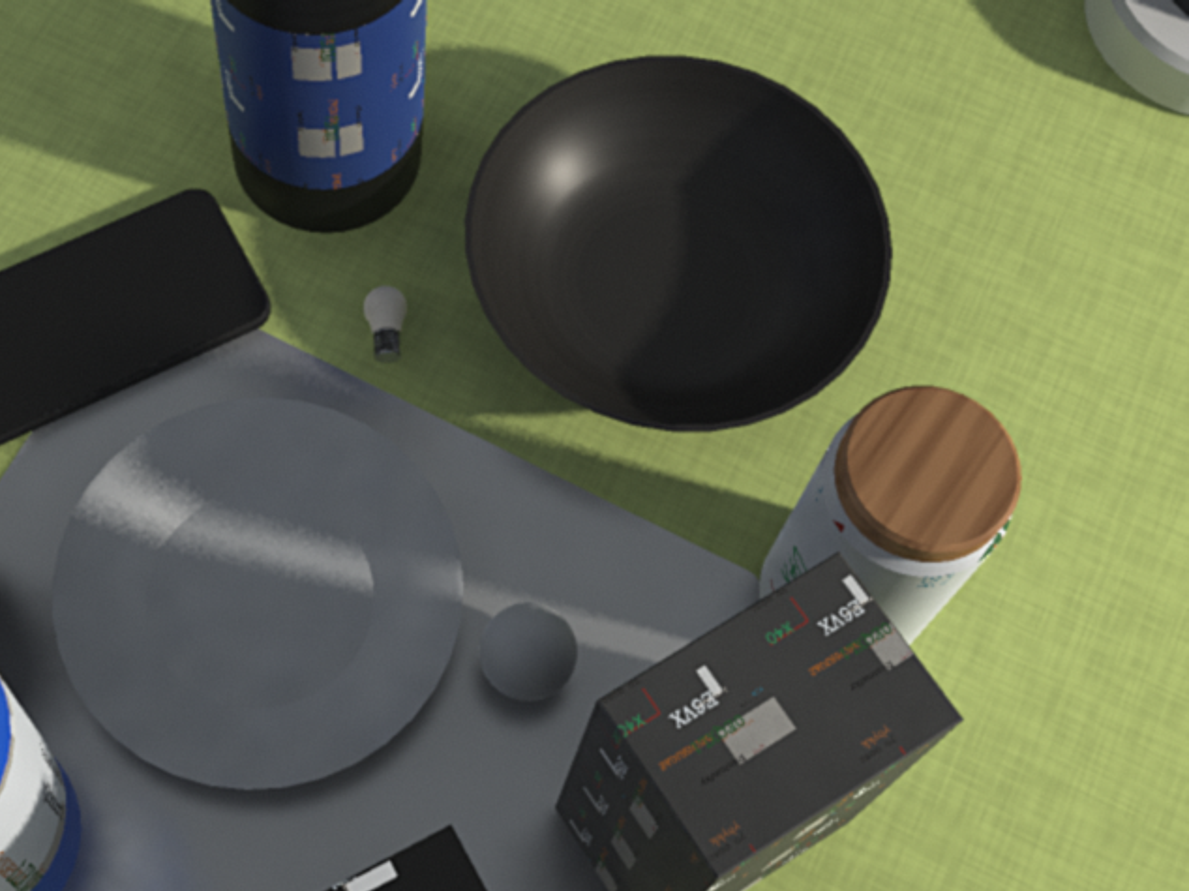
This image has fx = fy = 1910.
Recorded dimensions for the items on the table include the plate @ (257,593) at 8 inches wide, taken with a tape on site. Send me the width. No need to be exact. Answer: 8 inches
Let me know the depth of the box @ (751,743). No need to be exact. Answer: around 29 inches
